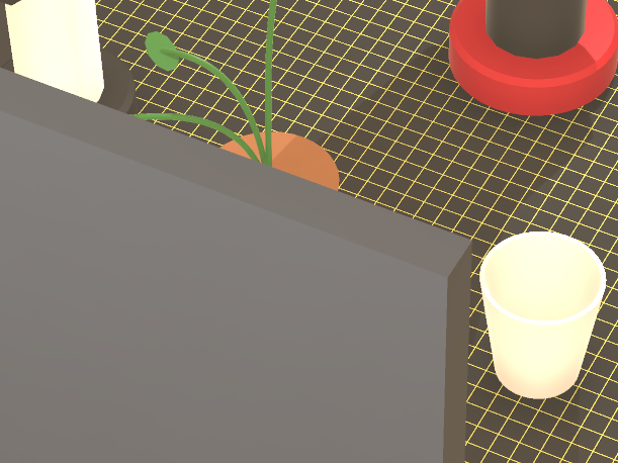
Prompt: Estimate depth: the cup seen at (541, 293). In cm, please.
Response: 163 centimeters

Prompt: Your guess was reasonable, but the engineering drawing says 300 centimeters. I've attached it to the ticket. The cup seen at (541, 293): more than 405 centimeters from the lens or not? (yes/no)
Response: No

